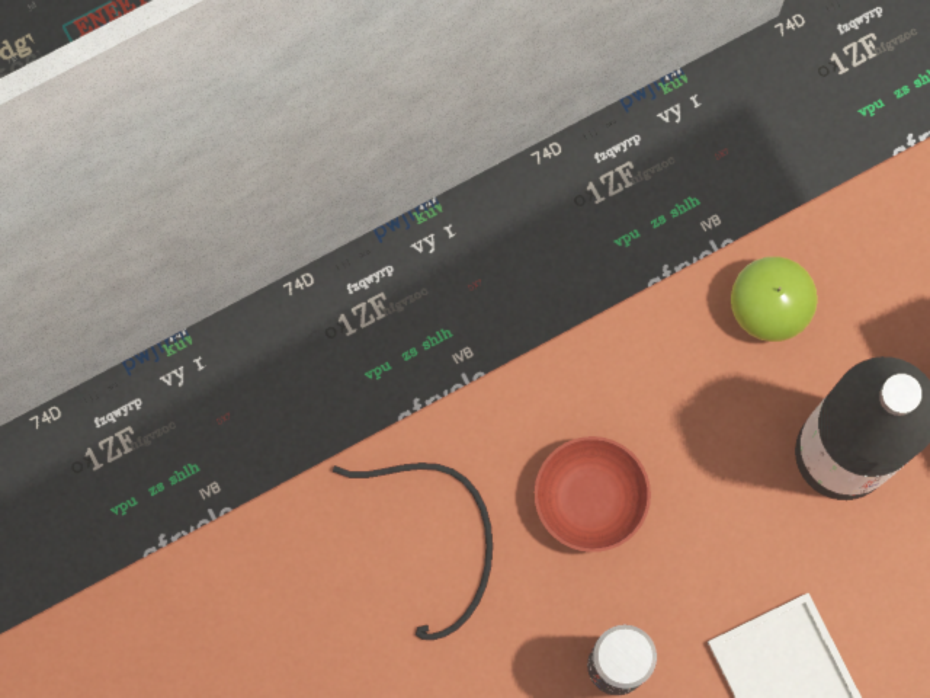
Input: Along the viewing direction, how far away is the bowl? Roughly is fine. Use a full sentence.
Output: The camera is separated from the bowl by 7 feet.
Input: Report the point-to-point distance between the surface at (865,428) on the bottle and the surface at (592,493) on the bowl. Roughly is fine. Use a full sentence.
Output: The segment joining the surface at (865,428) on the bottle and the surface at (592,493) on the bowl has a length of 1 foot.
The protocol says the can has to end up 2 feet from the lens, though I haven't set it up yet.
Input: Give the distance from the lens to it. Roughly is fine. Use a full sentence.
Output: In camera coordinates, the can has a depth of 7 feet.
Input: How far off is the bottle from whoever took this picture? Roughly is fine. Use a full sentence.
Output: The distance between the lens and the bottle is 6 feet.
